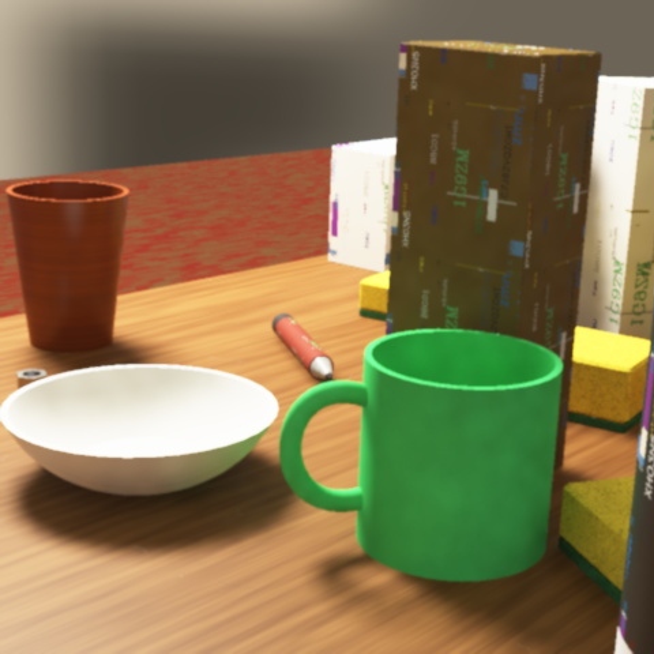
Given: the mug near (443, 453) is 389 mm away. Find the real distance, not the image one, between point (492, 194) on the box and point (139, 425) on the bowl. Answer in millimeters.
177 mm.
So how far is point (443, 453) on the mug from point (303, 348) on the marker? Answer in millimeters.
224 mm.
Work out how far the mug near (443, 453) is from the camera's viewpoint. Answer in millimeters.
389 mm.
